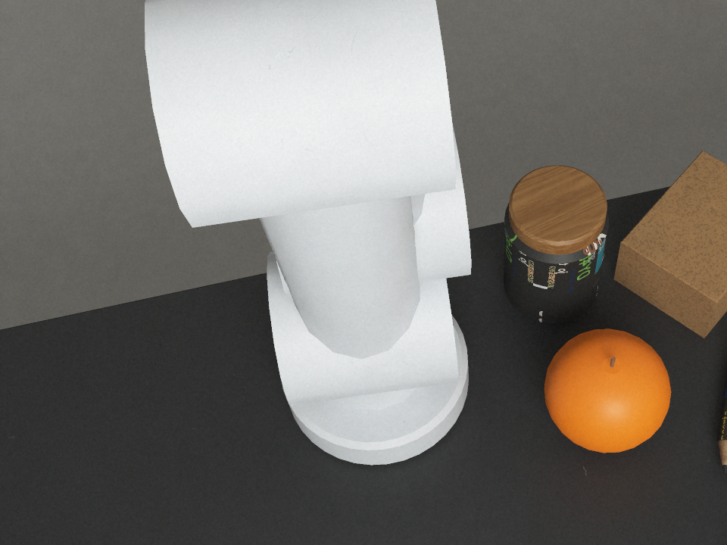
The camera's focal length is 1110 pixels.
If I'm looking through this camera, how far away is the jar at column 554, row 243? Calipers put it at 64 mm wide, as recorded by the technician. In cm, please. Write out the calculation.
Real size = 6.4 cm, as given
Opposite edges: (504, 243), (605, 245)
Apparent size = √((605 - 504)² + (245 - 243)²) = 101 px
Distance = focal length × real size / apparent size = 1110 × 6.4 / 101 = 70.3 cm
